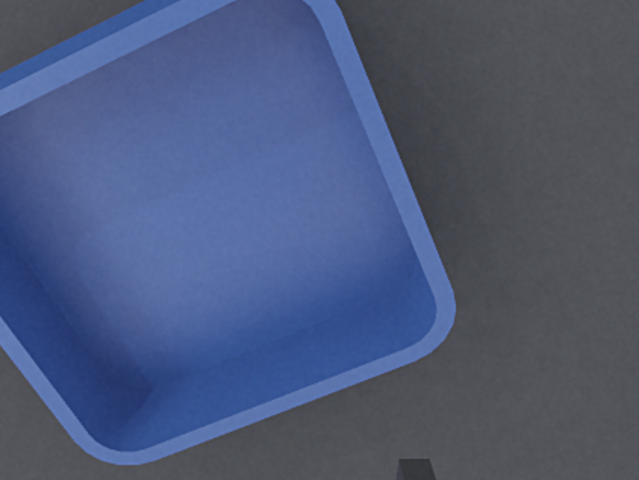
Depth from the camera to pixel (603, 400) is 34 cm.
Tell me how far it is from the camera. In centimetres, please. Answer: 34
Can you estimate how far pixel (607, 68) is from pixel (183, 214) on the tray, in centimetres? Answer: 15.5
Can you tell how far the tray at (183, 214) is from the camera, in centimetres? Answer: 28.2
